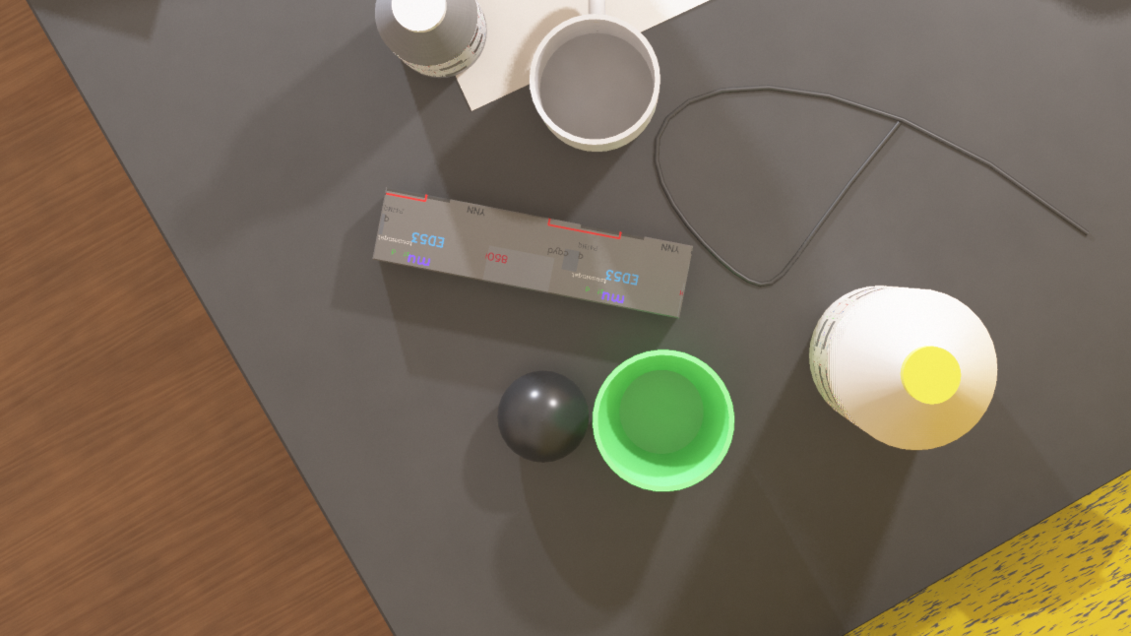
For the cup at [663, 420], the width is 0.3 ft.
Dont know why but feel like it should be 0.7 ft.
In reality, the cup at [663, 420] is 0.3 ft wide.
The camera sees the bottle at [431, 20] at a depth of 5.2 ft.
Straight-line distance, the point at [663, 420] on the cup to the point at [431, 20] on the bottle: 1.1 ft.
